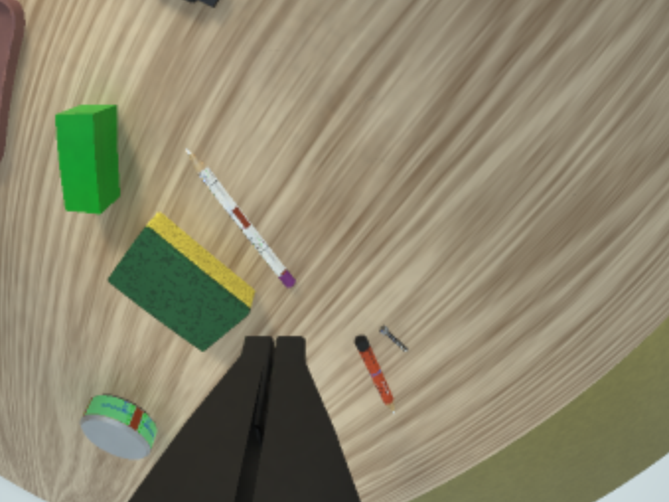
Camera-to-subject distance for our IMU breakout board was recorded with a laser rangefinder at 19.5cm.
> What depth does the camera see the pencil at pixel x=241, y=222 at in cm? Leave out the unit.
22.8
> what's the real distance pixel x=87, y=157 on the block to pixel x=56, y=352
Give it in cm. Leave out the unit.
24
